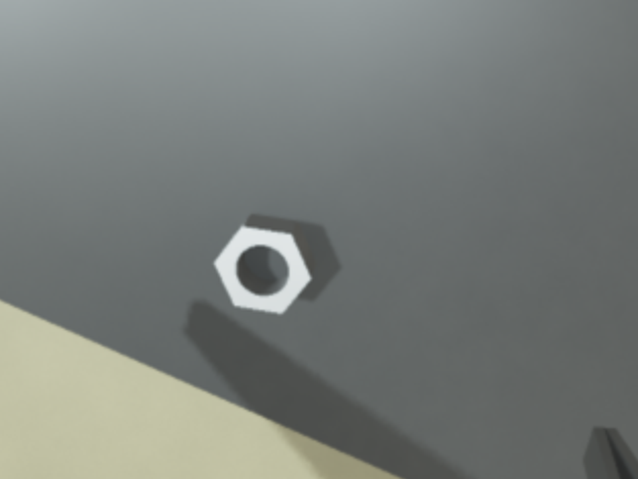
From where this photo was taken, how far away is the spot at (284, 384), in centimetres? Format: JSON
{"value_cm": 21}
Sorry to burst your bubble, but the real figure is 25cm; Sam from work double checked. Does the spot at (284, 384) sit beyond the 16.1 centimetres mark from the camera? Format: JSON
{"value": true}
